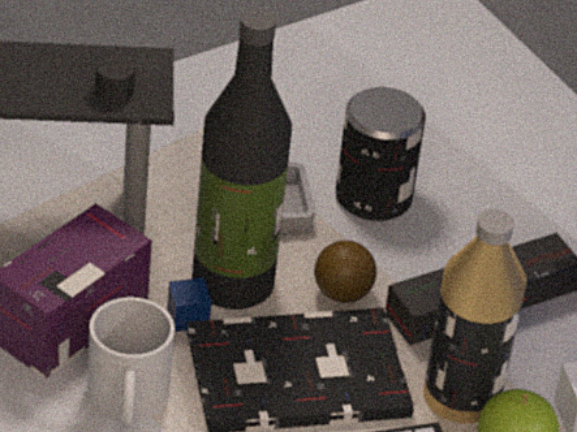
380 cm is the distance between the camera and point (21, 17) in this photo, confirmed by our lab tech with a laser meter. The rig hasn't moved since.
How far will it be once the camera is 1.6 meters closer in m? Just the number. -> 2.2
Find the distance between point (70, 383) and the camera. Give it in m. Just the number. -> 2.08
